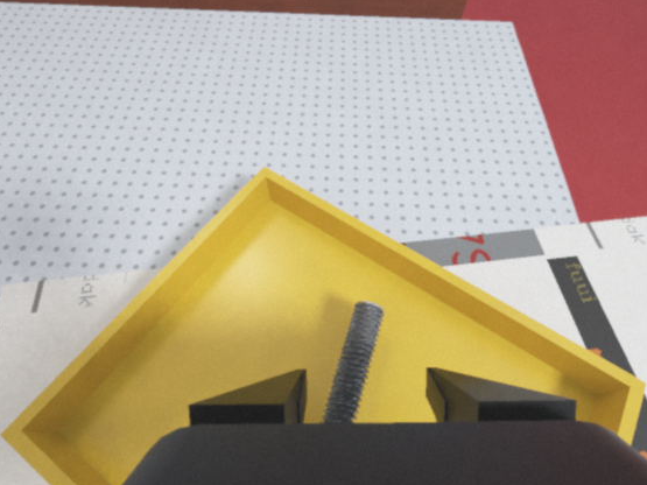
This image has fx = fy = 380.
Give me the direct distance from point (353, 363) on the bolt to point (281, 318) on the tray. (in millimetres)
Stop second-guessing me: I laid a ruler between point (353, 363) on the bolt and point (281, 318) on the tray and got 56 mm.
56
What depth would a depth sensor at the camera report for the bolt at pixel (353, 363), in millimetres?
179
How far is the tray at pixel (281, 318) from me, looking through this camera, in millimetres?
218
